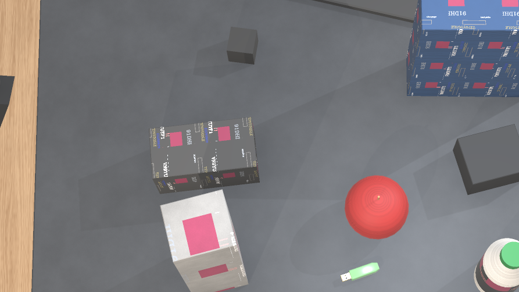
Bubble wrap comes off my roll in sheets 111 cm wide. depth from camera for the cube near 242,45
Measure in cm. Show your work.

Physical span ≈ 4.0 cm
Edge pixels: (228, 43), (256, 47)
Span in the image = √((256 − 228)² + (47 − 43)²) = 28 px
Focal length ≈ 1020 px
Depth = focal length × physical span / span in the image = 1020 × 4.0 / 28 = 145.7 cm
